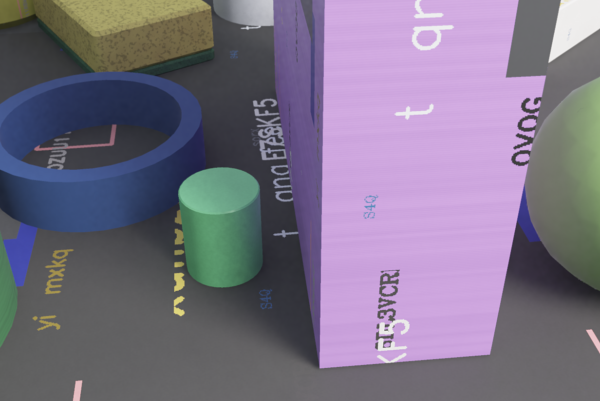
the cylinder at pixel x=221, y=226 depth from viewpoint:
10.3 inches.
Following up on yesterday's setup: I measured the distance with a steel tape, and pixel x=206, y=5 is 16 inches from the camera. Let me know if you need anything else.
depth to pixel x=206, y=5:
16 inches.
